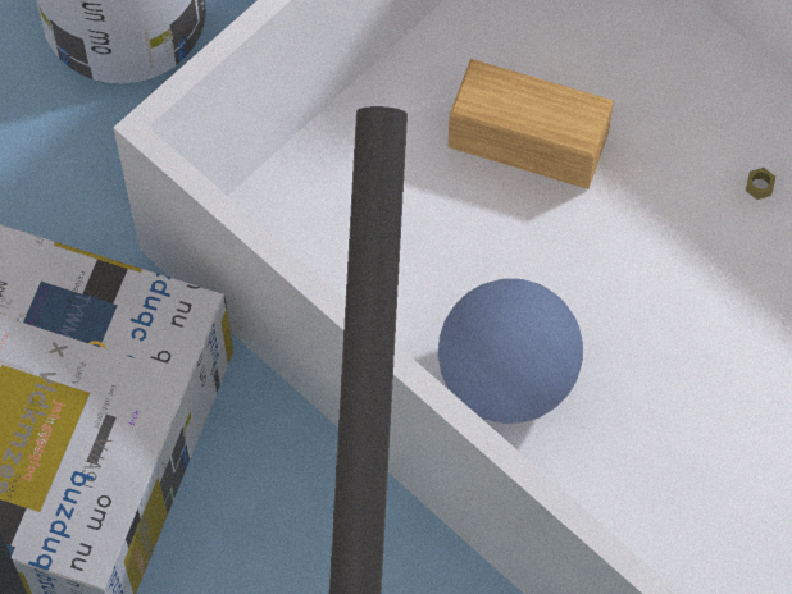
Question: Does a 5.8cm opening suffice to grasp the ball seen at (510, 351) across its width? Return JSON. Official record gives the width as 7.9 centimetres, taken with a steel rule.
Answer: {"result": false}

